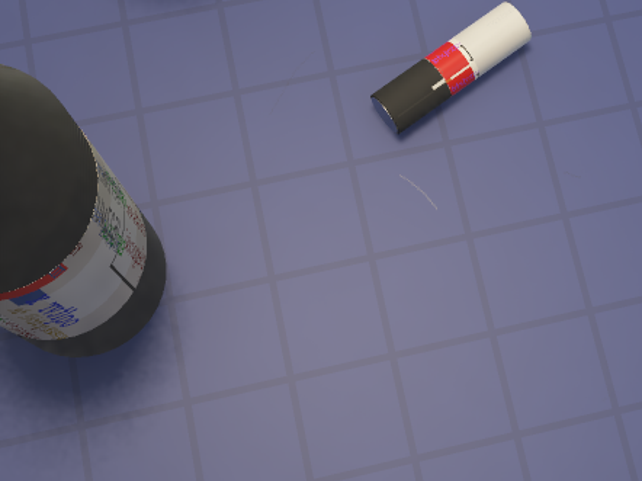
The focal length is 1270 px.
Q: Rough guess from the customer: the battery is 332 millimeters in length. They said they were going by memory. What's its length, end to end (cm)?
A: 6.7 centimetres.
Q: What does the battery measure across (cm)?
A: 1.8 centimetres.
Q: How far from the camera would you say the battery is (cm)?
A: 48 centimetres.
